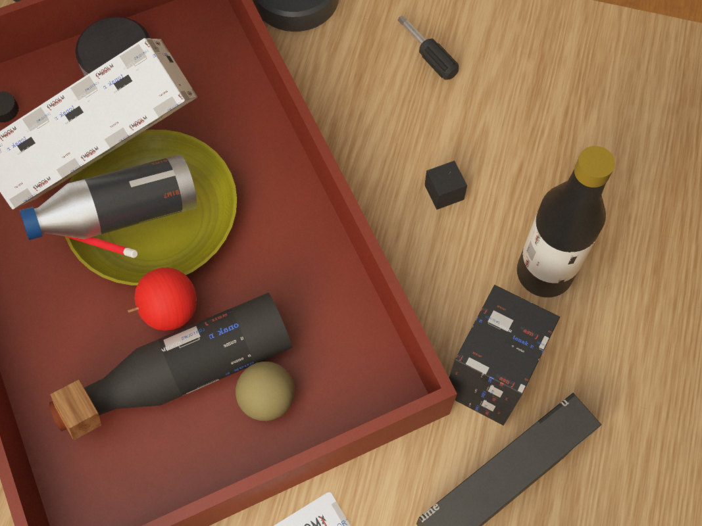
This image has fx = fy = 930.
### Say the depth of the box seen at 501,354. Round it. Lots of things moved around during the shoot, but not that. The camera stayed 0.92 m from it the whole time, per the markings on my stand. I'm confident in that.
0.92 m

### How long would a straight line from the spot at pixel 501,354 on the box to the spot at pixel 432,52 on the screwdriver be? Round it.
0.45 m

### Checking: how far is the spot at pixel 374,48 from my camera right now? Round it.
1.23 m

